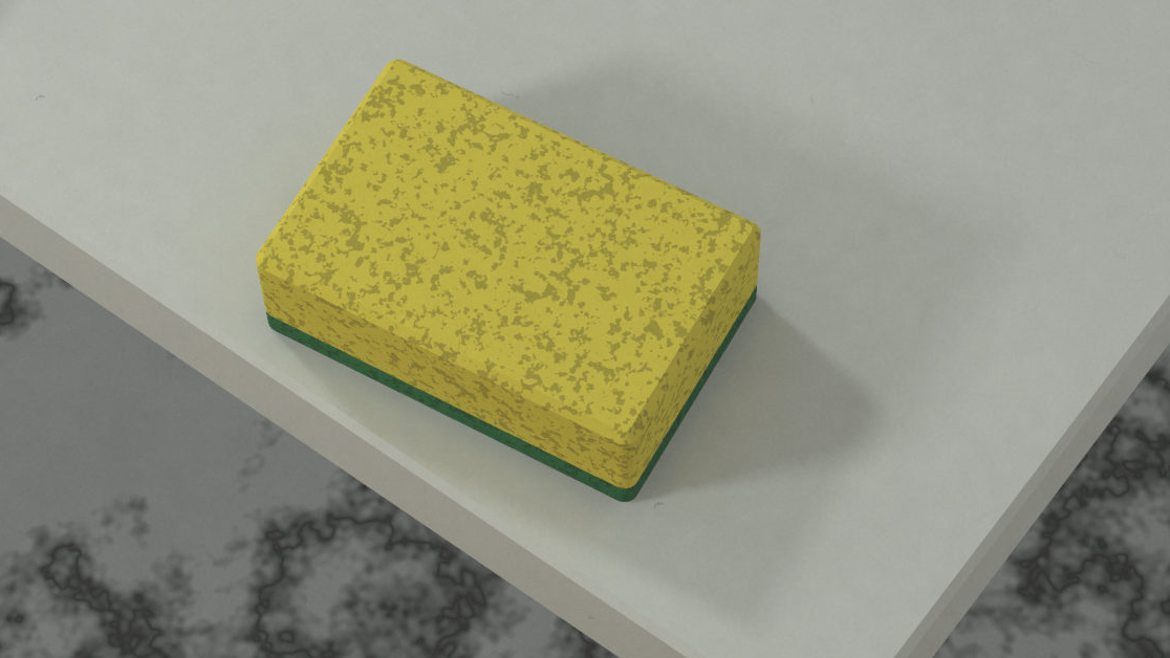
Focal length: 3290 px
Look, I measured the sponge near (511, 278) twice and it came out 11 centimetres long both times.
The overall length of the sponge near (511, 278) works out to 11 centimetres.
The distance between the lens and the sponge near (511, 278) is 79.8 centimetres.
